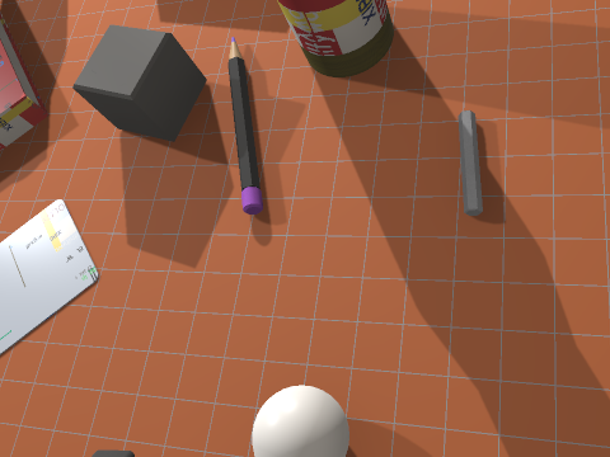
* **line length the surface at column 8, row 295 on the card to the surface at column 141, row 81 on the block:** 11.6 centimeters
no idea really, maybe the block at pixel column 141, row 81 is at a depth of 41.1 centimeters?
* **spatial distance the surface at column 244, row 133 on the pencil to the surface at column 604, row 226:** 15 centimeters
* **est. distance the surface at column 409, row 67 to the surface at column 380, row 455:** 15.9 centimeters
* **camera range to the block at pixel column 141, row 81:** 25.3 centimeters
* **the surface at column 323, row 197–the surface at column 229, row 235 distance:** 4.3 centimeters
